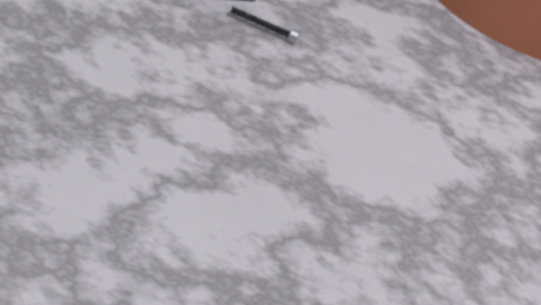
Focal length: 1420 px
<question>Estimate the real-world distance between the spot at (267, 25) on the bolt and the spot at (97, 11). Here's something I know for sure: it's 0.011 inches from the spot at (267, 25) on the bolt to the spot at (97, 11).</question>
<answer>I think there's been a mix-up: it looks like 2 inches, not 0.011 inches.</answer>
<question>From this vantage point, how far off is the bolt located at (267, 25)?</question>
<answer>18 inches, roughly.</answer>
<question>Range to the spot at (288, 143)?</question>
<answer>16 inches, roughly.</answer>
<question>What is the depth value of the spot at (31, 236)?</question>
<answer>Maybe 13 inches.</answer>
